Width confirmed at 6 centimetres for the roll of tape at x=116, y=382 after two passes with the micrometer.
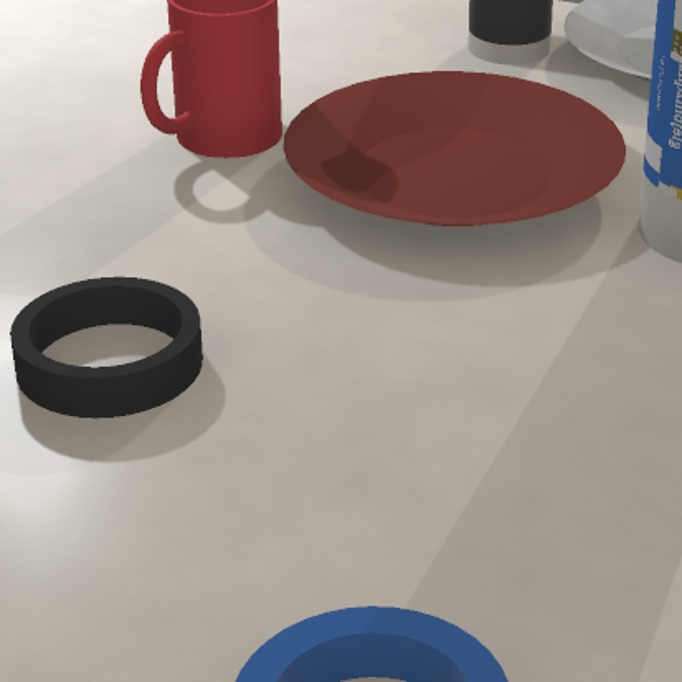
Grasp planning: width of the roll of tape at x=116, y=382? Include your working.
Actual size = 6.0 cm, as given
So the width is 6.0 cm.
